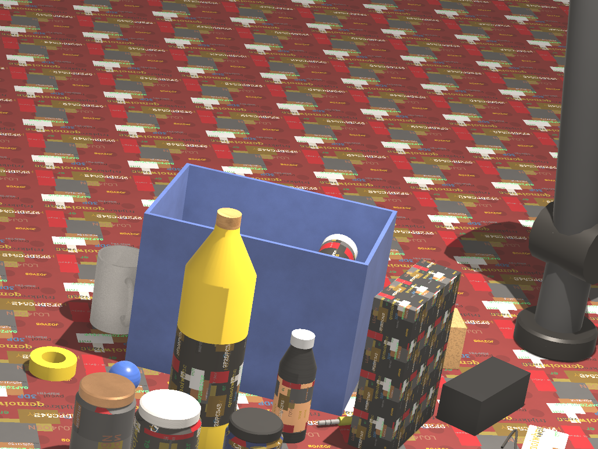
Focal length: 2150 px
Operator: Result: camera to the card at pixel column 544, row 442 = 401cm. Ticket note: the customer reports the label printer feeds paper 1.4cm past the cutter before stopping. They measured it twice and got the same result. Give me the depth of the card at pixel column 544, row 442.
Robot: 401cm
